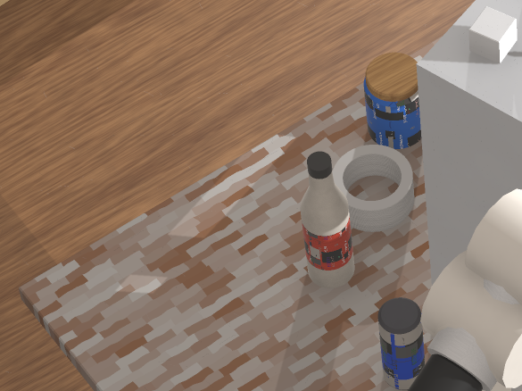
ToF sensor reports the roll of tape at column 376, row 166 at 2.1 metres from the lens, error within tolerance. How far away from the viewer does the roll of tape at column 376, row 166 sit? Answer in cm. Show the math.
Depth = 210.0 cm (as stated)
There's nothing to calculate: the depth is 210.0 cm.
